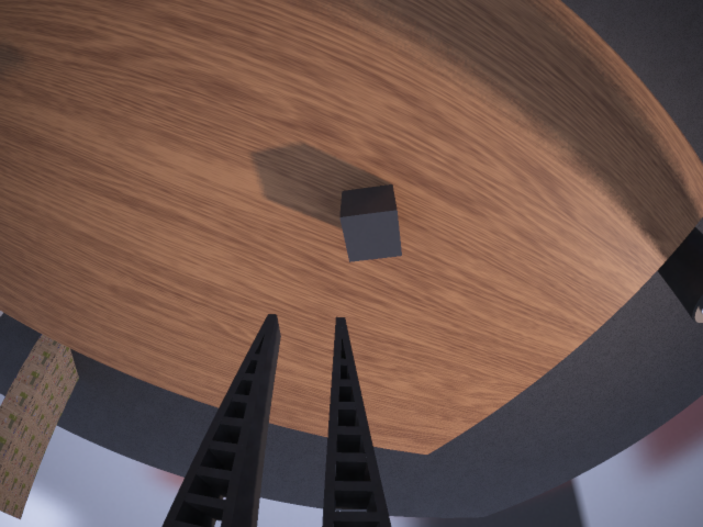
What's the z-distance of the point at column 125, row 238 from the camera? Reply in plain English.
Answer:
That's 281 mm.
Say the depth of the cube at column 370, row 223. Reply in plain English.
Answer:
It's 227 mm away.
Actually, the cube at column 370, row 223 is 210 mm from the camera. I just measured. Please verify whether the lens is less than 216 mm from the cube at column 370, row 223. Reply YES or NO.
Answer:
YES
